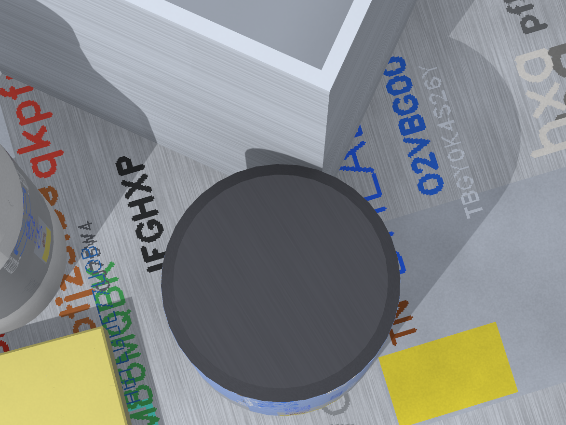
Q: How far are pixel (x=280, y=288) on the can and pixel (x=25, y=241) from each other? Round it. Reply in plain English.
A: About 3 inches.
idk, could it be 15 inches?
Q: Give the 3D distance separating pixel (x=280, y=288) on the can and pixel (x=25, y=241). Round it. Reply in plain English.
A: Approximately 3 inches.
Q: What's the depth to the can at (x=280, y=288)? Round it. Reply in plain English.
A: Estimated at 23 inches.
